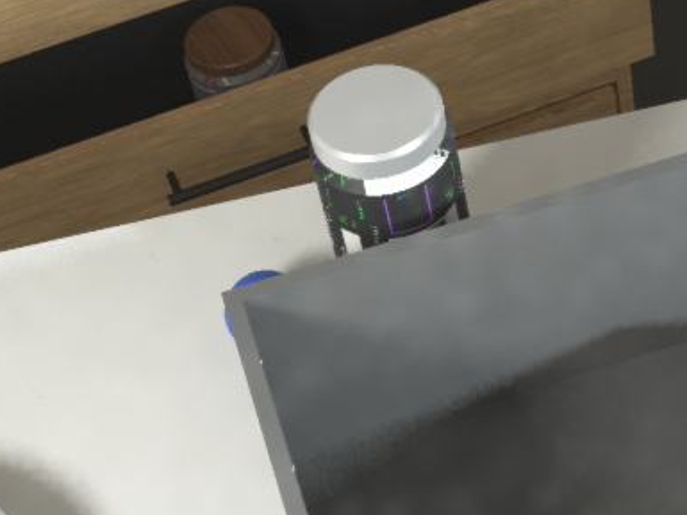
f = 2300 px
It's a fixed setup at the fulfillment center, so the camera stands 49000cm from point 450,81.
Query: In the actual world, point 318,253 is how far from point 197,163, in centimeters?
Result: roughly 89.9cm
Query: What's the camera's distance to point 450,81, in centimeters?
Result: I think there's been a mix-up: it looks like 205.6cm, not 49000cm.
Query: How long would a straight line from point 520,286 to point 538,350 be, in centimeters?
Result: roughly 4.7cm
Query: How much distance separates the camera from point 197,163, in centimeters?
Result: roughly 202.9cm
